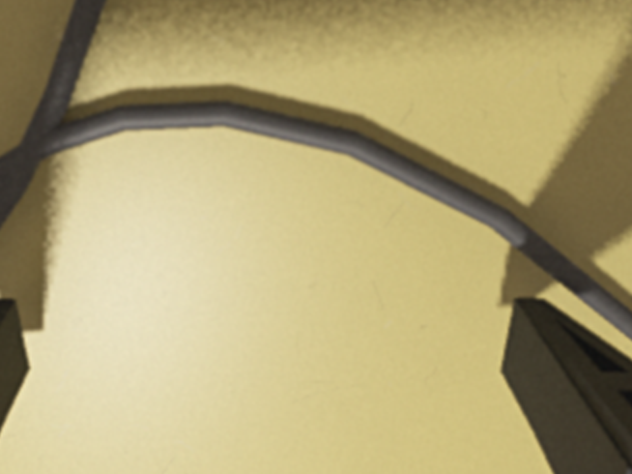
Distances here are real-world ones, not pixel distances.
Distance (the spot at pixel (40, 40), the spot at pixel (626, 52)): 4in
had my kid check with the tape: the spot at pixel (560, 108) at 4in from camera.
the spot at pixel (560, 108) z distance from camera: 4in
